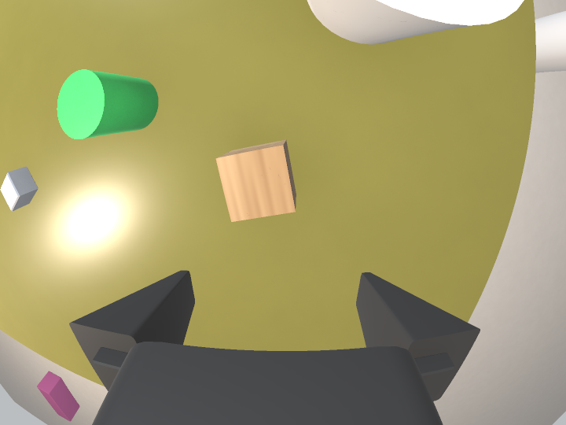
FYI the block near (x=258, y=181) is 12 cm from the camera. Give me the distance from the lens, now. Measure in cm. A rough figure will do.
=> 12 cm
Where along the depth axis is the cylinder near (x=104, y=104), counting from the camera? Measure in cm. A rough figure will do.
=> About 9 cm
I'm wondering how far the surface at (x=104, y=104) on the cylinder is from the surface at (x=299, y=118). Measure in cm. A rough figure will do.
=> About 9 cm
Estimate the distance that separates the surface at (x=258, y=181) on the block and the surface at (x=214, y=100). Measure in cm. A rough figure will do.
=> About 6 cm
